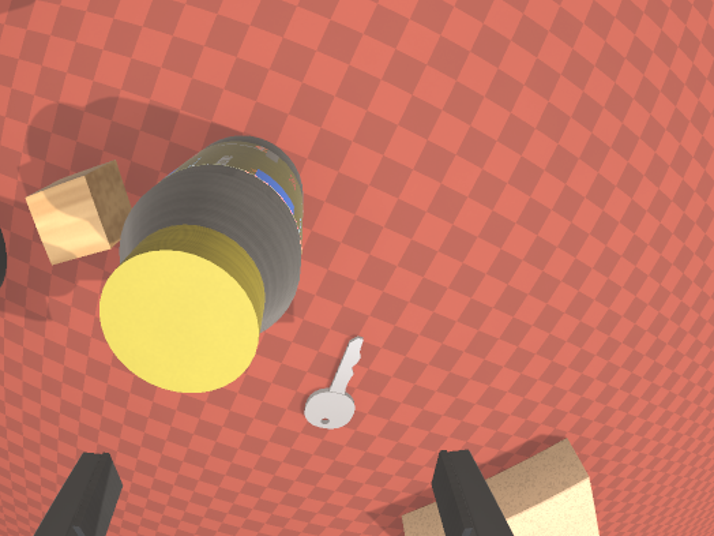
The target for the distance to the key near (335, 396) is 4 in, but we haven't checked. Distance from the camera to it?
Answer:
~7.6 in
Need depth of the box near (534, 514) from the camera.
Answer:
~8.2 in
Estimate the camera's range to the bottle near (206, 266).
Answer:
~2.7 in
